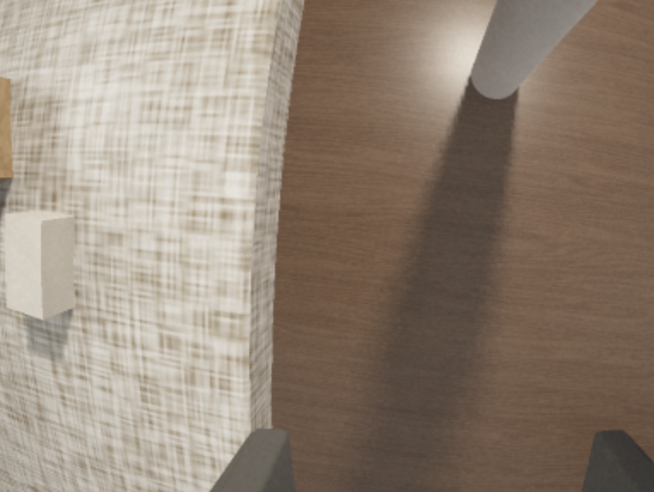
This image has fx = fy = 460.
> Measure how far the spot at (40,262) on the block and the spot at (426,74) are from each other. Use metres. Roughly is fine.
From the spot at (40,262) on the block to the spot at (426,74) it is 0.76 m.
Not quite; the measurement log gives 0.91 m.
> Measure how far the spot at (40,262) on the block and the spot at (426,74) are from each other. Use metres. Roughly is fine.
The straight-line distance between the spot at (40,262) on the block and the spot at (426,74) is 0.91 m.
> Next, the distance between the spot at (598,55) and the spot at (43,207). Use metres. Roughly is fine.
The direct distance between the spot at (598,55) and the spot at (43,207) works out to 1.06 m.
